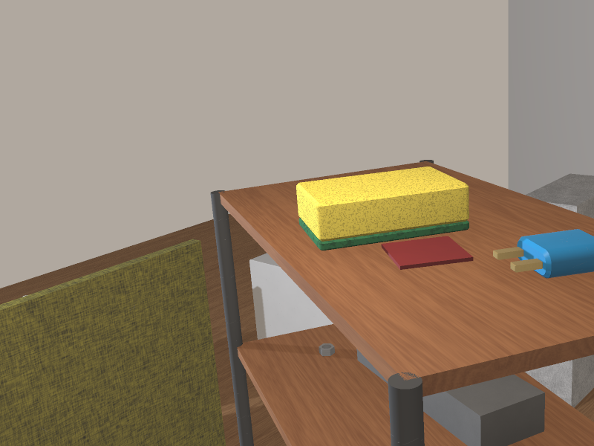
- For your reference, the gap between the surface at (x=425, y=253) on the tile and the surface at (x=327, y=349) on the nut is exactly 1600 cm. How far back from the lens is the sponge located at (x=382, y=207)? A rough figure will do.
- roughly 47 cm
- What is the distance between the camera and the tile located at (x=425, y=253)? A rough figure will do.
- roughly 44 cm
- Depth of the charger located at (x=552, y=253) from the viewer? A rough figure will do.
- roughly 39 cm
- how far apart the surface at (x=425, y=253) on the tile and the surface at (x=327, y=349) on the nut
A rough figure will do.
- That 1600 cm doesn't fit this picture. I'd estimate 24 cm.
